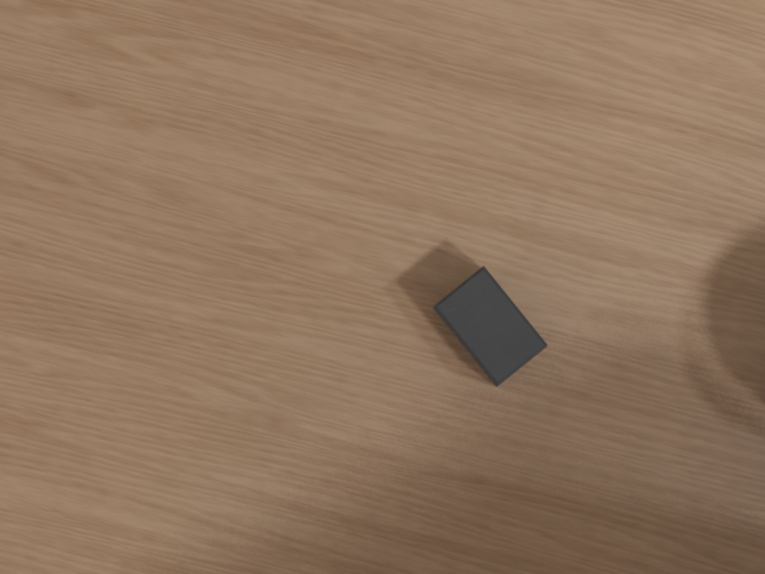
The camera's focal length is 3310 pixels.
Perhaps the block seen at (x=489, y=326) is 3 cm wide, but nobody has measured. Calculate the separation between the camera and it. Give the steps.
Real size: about 2.7 cm
Endpoints: (464, 346), (515, 305)
Apparent size = sqrt((515 - 464)^2 + (346 - 305)^2) = 65 px
Depth = focal length * real size / apparent size = 3310 * 2.7 / 65 = 137.5 cm
